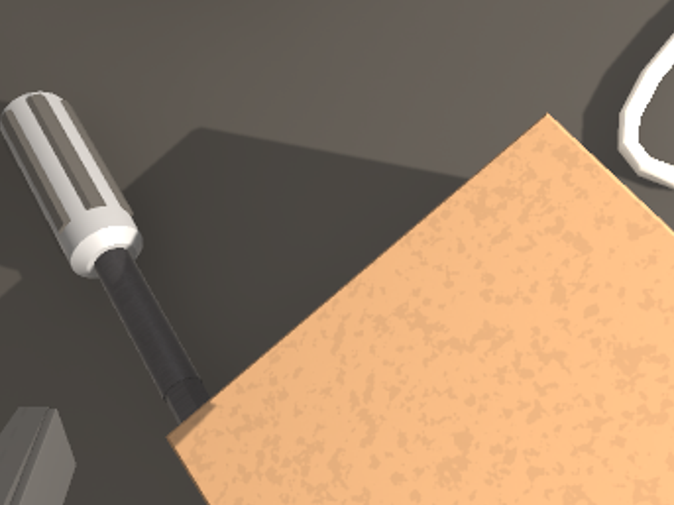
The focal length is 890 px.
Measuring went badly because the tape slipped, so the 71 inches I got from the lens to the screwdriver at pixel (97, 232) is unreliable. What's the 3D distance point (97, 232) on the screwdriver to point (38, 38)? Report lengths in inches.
3.5 inches
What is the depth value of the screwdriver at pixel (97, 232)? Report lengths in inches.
8.6 inches
